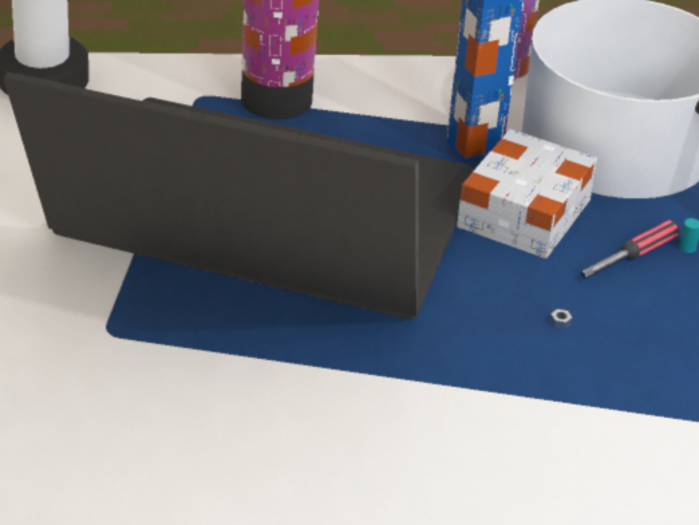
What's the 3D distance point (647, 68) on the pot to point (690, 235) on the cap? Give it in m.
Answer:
about 0.27 meters
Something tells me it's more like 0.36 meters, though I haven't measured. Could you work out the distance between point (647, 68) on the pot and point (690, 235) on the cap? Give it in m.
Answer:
about 0.27 meters
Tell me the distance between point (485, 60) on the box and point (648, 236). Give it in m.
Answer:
about 0.23 meters
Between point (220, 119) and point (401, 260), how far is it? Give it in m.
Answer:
about 0.2 meters
